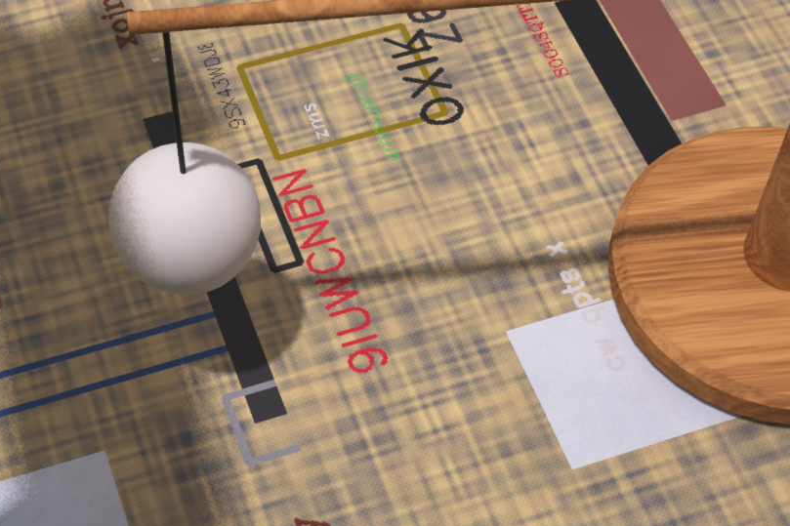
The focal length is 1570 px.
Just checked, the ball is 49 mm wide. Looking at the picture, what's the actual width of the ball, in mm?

49

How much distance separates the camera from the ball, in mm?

497

